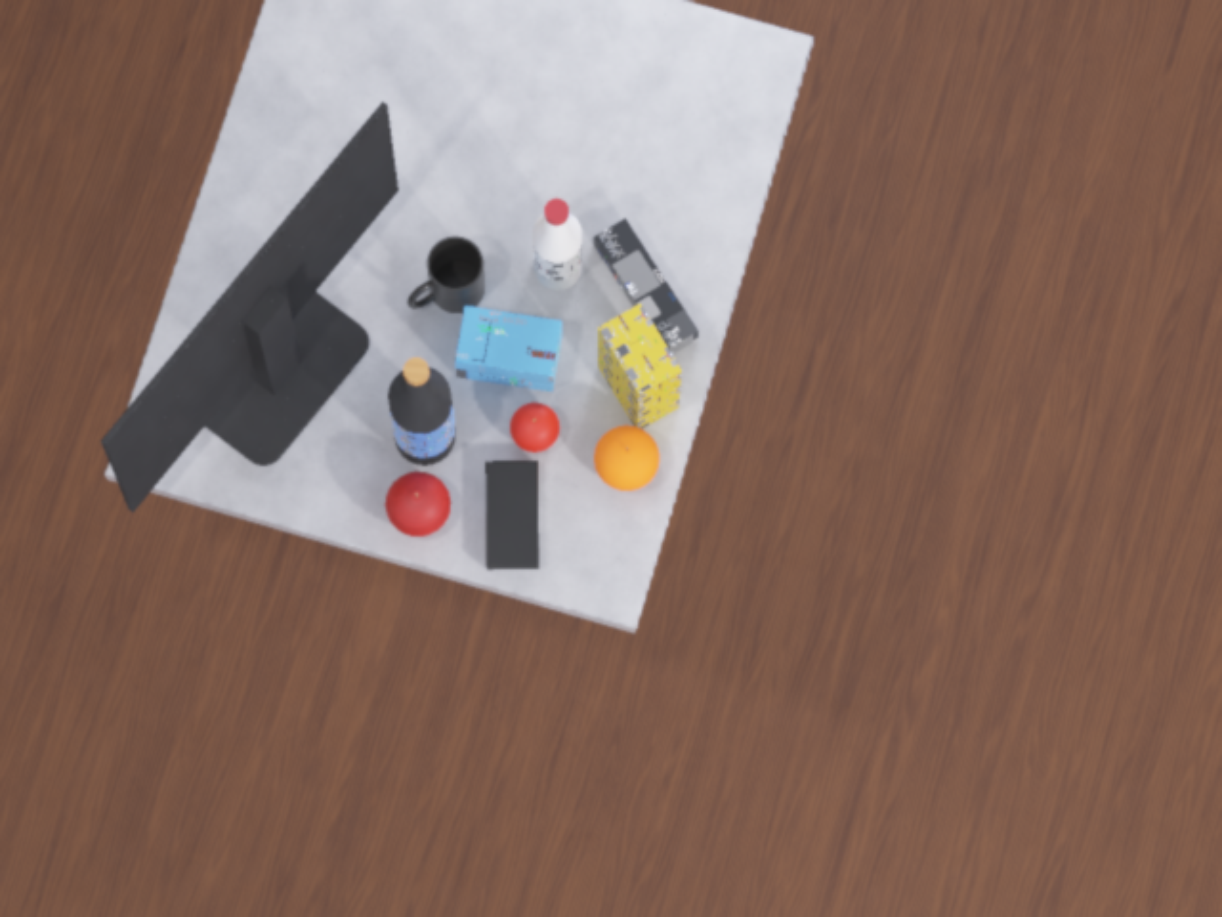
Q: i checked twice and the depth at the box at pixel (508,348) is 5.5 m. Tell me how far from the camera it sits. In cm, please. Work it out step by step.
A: Distance from the camera ≈ 550.0 cm (from the question)
No estimate is needed, so the answer is 550.0 cm.
